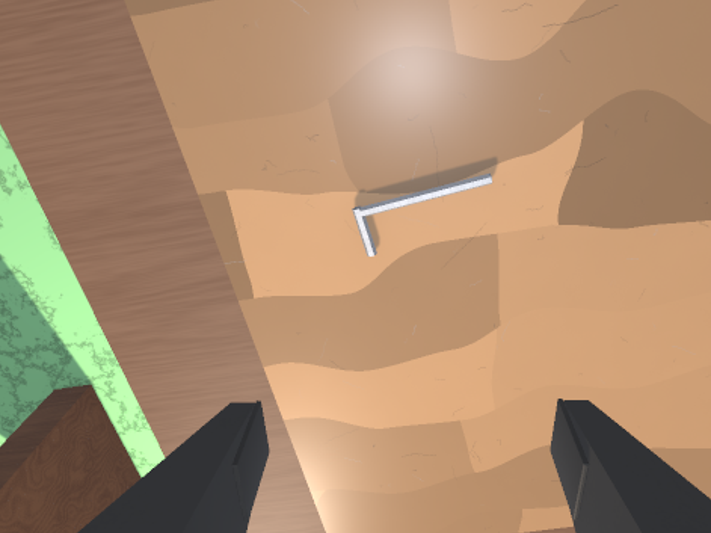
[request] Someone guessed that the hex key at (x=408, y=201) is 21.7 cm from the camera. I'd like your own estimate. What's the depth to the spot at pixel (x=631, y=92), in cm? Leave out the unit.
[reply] 21.8
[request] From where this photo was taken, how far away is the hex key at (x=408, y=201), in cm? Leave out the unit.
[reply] 24.4
